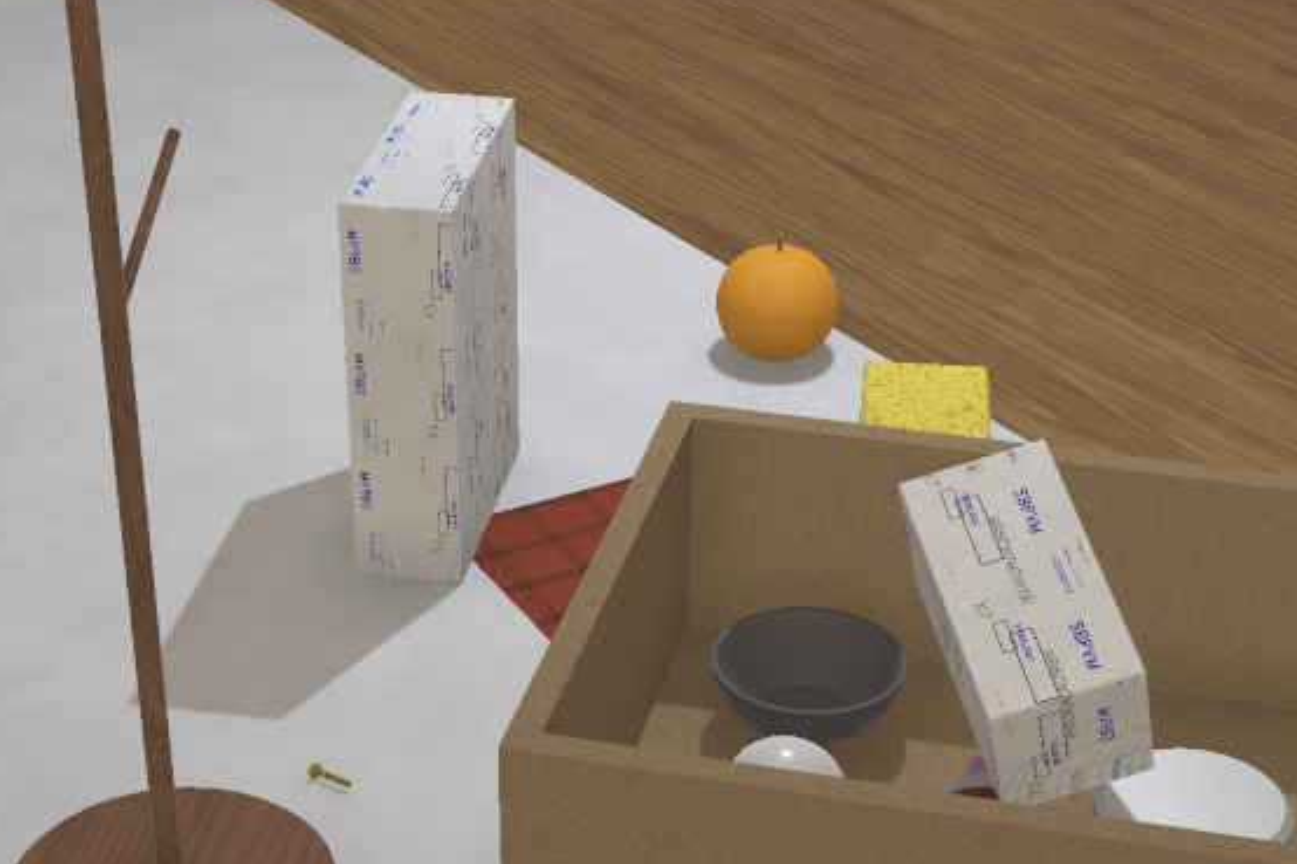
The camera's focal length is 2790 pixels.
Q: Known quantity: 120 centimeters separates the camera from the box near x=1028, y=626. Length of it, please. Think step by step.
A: Depth = 120.0 cm (as stated)
Opposite edges: (968, 463), (1090, 785)
Span in the image = √((1090 - 968)² + (785 - 463)²) = 344 px
Physical span = depth × span in the image / focal length = 120.0 × 344 / 2790 = 14.8 cm
